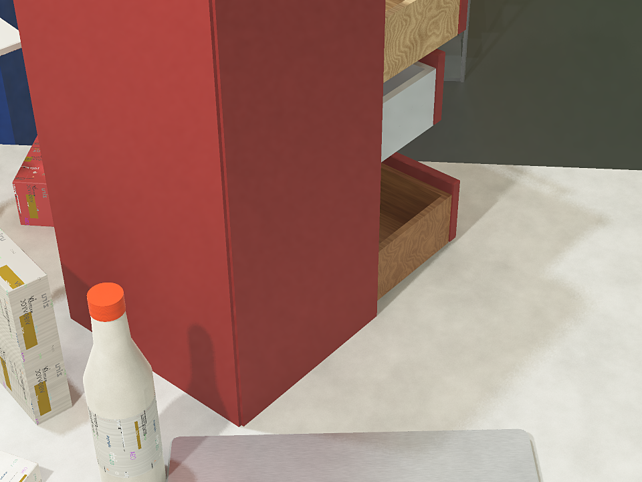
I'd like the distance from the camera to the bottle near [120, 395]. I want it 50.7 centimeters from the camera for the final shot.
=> It's 102.6 centimeters away.
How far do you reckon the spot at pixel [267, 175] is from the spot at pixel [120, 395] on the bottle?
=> Around 22.6 centimeters.
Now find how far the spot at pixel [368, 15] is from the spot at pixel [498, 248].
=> Somewhere around 42.7 centimeters.
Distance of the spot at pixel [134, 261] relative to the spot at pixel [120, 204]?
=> Around 6.4 centimeters.
